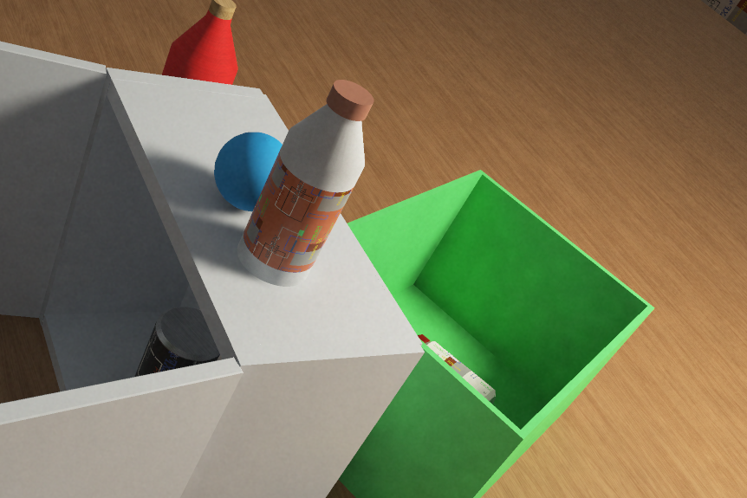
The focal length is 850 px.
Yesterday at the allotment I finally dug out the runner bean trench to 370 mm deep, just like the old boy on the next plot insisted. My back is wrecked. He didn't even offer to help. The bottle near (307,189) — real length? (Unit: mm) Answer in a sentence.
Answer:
I'd say 163 mm.
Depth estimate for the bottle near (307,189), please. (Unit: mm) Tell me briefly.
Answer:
Maybe 592 mm.
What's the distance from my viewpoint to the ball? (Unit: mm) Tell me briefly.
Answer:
Maybe 657 mm.
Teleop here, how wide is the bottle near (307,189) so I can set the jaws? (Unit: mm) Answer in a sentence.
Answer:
My estimate is 57 mm.
